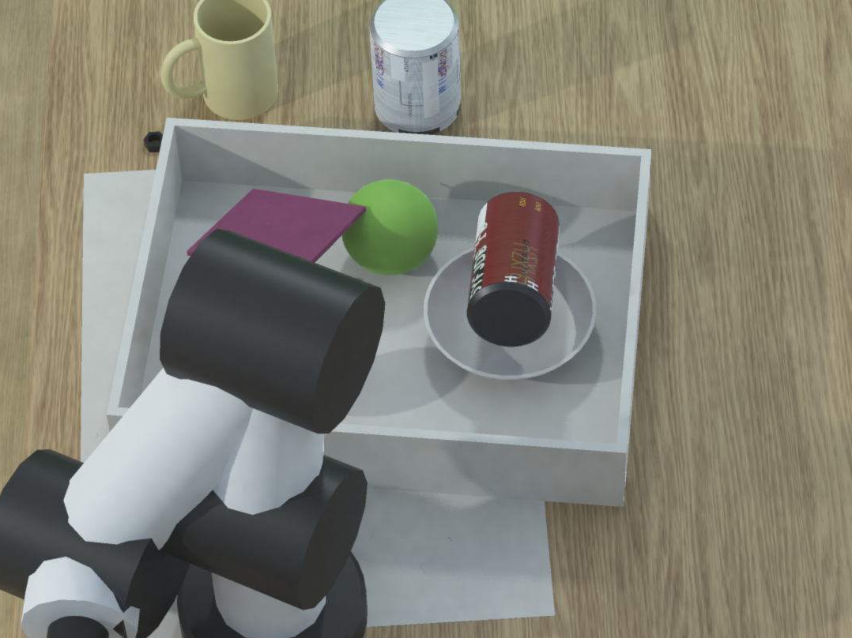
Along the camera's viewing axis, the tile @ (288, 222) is 251 centimetres out.
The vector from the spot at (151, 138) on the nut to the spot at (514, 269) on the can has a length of 40 centimetres.
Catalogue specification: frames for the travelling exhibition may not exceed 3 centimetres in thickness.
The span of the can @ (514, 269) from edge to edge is 7 centimetres.
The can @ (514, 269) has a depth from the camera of 243 centimetres.
